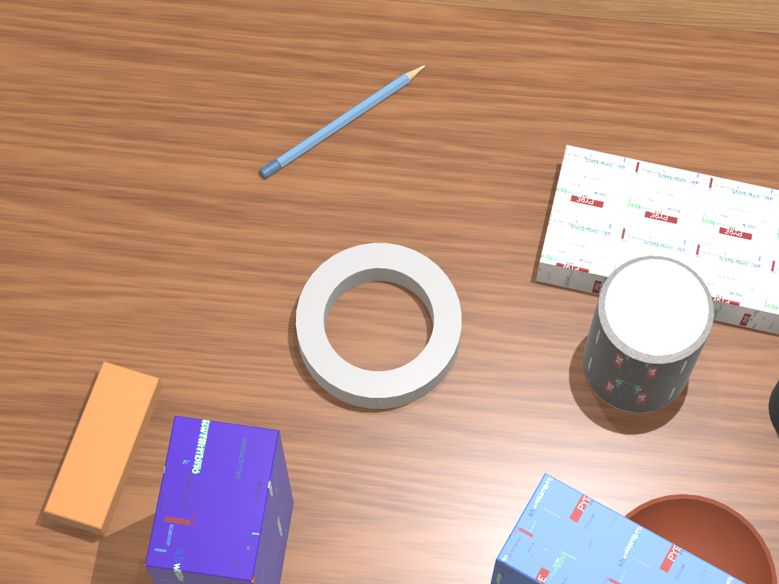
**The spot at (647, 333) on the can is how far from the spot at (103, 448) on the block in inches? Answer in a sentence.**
The straight-line distance between the spot at (103, 448) on the block and the spot at (647, 333) on the can is 14.5 inches.

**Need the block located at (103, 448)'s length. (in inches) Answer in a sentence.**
The true length of the block located at (103, 448), not its pixel size, is 4.4 inches.

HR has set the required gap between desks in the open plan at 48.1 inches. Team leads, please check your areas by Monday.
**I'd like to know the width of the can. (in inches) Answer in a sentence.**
The width of the can is 2.8 inches.

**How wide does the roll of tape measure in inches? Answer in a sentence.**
The span of the roll of tape from edge to edge is 4.4 inches.

